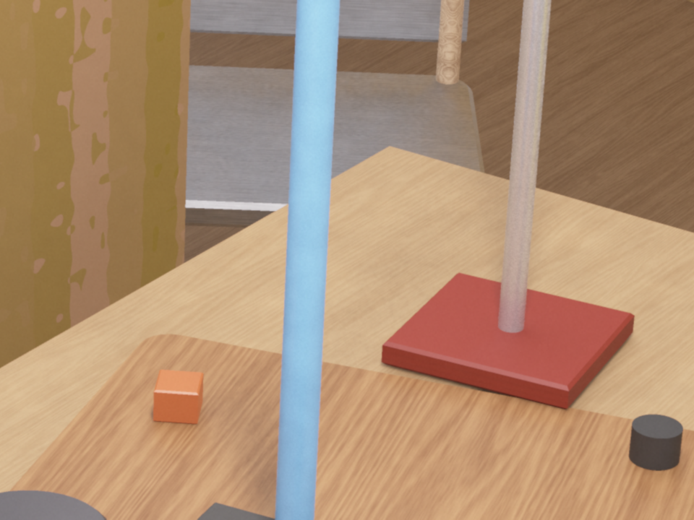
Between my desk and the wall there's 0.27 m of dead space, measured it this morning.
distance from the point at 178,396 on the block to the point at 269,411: 0.06 m
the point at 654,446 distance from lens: 1.47 m
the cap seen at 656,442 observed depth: 1.46 m
